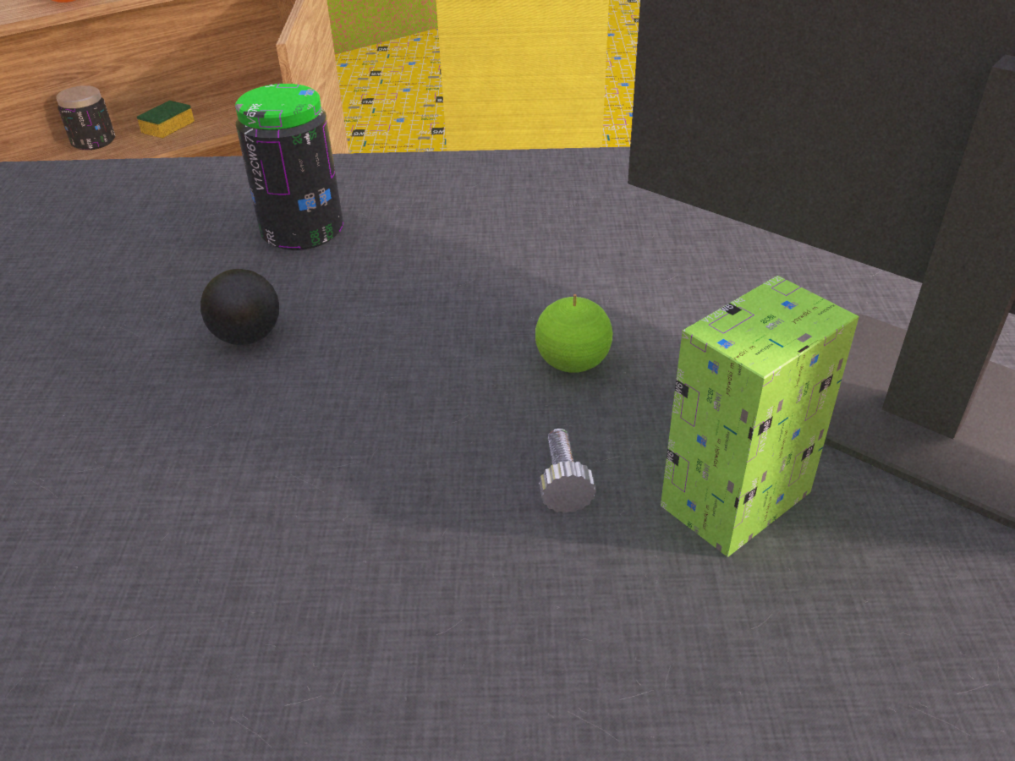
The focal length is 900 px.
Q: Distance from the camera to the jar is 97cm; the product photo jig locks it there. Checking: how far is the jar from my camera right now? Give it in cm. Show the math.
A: Distance ≈ 97.0 cm (from the question)
There's nothing to calculate: the depth is 97.0 cm.
